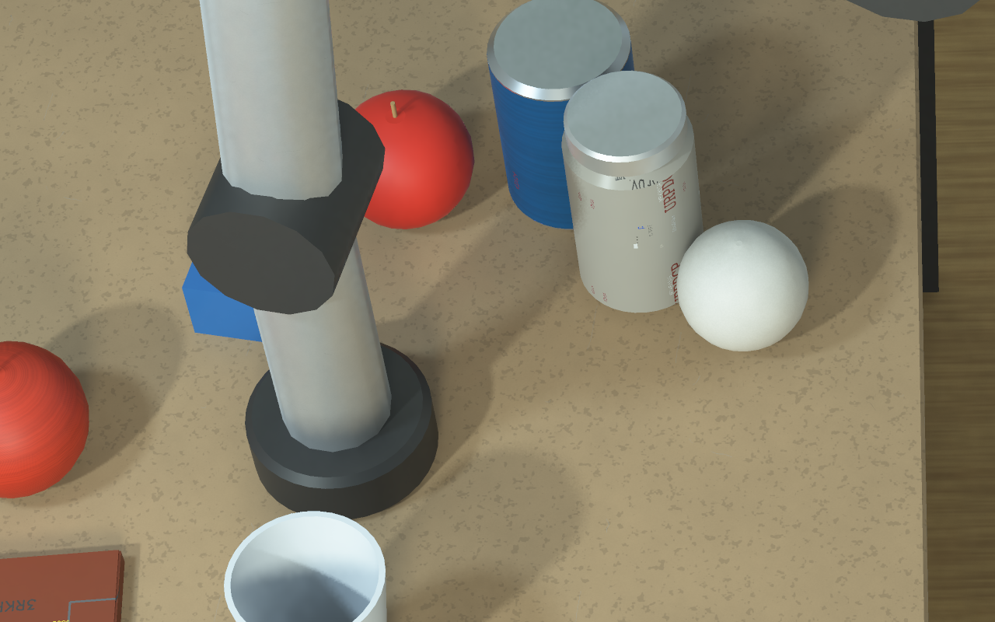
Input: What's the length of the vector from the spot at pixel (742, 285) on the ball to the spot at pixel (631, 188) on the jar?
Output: approx. 7 cm
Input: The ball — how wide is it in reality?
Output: approx. 7 cm
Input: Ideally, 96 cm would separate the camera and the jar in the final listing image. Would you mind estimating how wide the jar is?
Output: approx. 7 cm
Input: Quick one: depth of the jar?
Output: approx. 171 cm
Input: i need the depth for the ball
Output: approx. 172 cm
